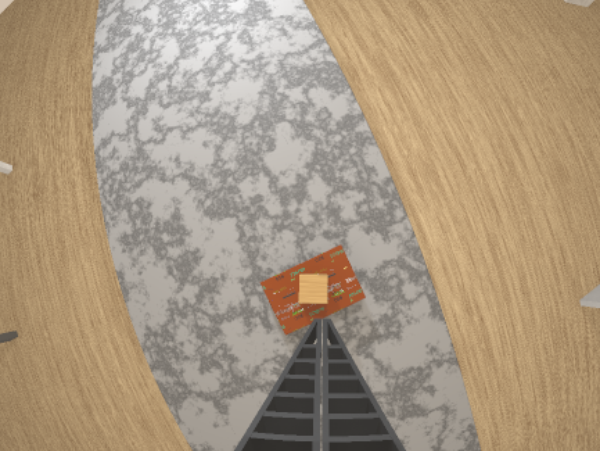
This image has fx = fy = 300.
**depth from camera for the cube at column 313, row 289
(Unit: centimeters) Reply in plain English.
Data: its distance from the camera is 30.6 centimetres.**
The depth is 30.6 centimetres.

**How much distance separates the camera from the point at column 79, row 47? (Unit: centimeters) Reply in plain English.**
Depth: 120.9 centimetres.

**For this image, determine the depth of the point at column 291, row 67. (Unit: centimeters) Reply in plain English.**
The depth is 40.8 centimetres.

